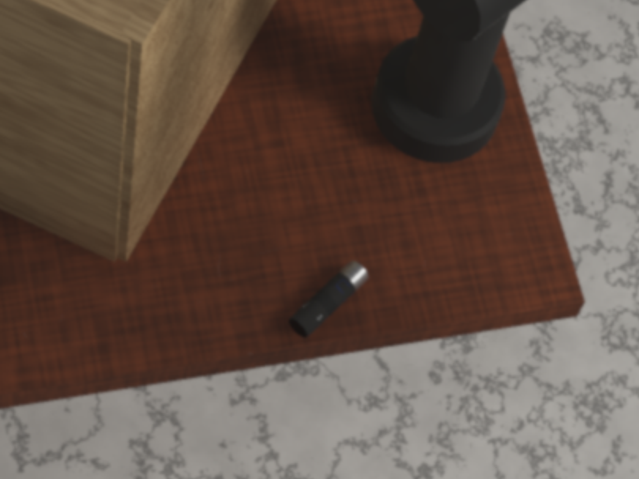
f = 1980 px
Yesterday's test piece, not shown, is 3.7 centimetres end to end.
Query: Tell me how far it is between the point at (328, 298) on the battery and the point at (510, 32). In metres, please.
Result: 1.2 m
